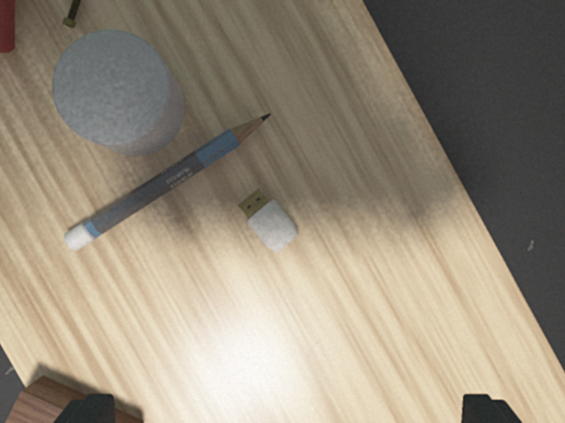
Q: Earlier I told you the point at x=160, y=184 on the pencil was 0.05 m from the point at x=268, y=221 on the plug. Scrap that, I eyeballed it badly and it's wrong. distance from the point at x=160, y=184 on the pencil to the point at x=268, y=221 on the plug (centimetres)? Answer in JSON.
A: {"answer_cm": 5.8}
